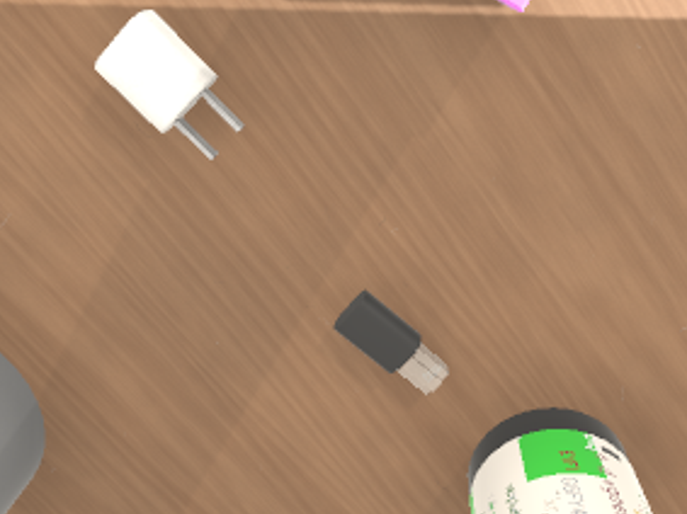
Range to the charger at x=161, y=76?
approx. 0.24 m
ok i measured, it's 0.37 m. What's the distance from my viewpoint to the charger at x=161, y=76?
0.37 m
